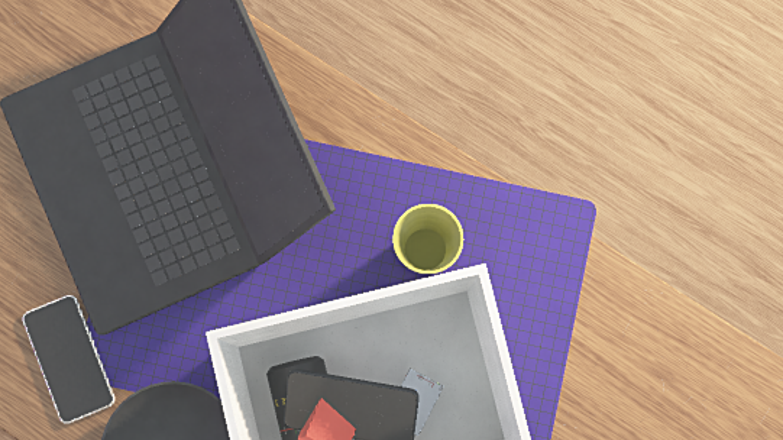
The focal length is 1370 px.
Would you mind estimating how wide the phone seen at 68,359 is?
about 0.2 feet
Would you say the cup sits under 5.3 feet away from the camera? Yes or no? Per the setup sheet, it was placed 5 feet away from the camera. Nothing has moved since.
yes
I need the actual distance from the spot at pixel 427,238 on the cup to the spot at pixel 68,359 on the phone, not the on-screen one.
about 1.4 feet
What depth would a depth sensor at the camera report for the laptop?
about 5 feet
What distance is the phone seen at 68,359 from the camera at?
about 4.9 feet
